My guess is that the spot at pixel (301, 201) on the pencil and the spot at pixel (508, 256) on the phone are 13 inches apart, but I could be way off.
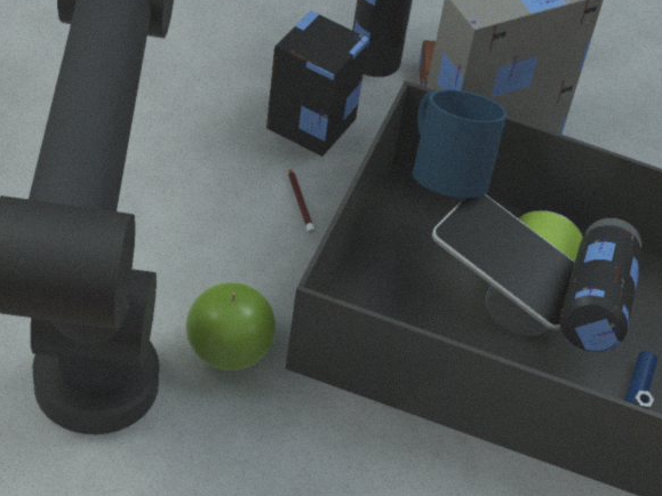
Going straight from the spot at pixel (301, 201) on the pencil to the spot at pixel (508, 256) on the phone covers 9.6 inches.
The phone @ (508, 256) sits 56.3 inches from the camera.
